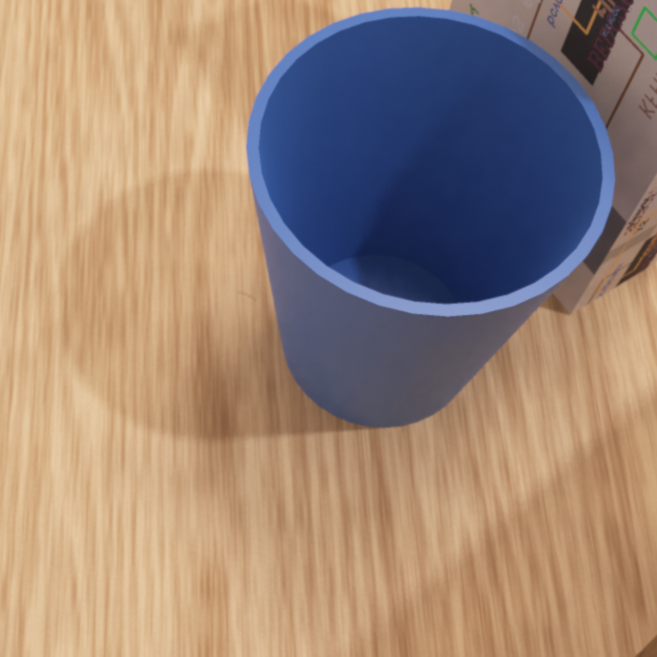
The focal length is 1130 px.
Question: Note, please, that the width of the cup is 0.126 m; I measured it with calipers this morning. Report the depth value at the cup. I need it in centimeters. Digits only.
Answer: 42.9

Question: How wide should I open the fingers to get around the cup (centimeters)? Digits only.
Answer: 12.6

